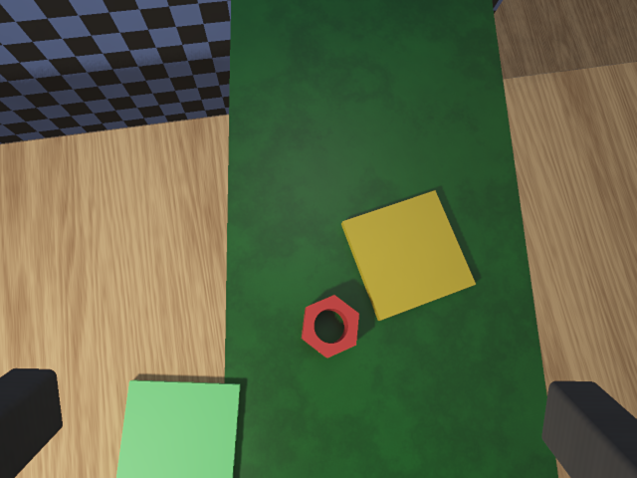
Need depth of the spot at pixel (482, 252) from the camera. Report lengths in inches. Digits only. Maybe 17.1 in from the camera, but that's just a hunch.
13.7
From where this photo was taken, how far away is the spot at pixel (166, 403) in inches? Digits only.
11.8
